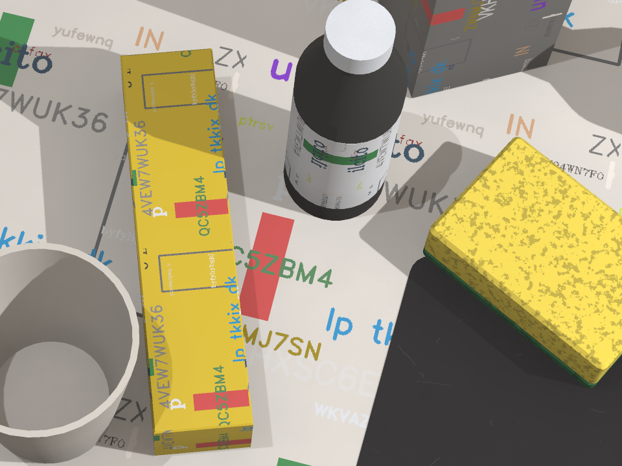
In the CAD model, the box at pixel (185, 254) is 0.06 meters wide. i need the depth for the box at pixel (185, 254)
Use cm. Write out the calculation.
Physical span: about 6.0 cm (your figure)
Edge pixels: (137, 255), (233, 247)
Span in the image = sqrt((233 - 137)^2 + (255 - 247)^2) = 96 px
Focal length: about 1850 px
Depth = focal length * physical span / span in the image = 1850 * 6.0 / 96 = 115.6 cm
